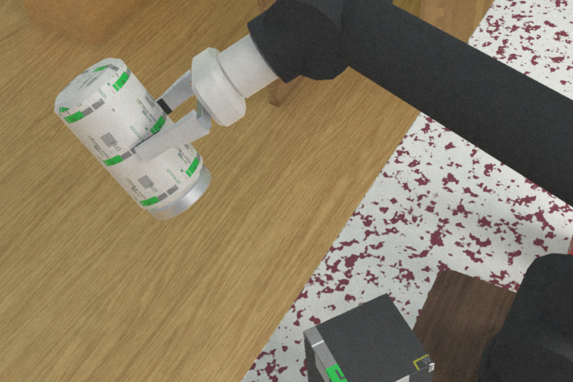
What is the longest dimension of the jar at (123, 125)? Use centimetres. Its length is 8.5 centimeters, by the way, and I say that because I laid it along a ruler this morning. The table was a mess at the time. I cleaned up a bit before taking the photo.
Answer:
8.5 cm
